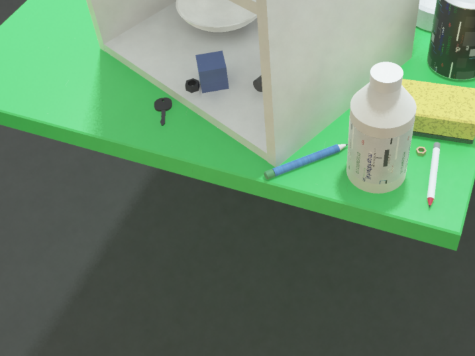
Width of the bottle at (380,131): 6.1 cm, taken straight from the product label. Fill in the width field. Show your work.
Real span ≈ 6.1 cm (your figure)
So the width is 6.1 cm.
